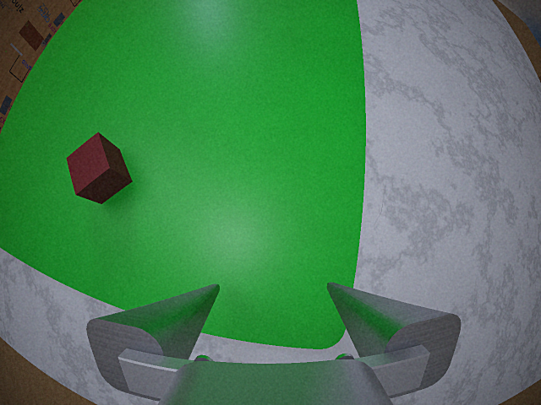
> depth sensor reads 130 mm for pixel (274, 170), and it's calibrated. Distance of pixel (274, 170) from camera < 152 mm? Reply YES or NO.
YES
